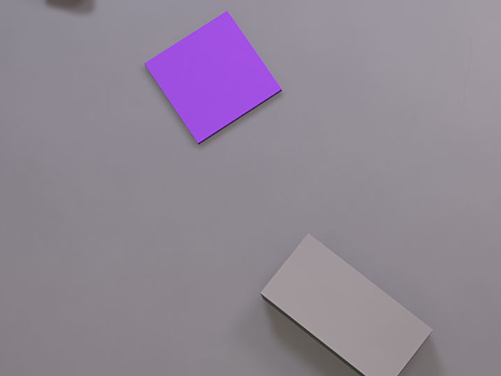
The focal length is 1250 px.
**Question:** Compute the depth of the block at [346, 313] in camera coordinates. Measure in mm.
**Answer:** 565 mm.

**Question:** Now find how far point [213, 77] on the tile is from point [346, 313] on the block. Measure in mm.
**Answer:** 135 mm.

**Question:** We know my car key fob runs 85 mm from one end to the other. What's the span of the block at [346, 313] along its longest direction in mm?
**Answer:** 72 mm.

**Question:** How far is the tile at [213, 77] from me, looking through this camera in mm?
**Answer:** 603 mm.

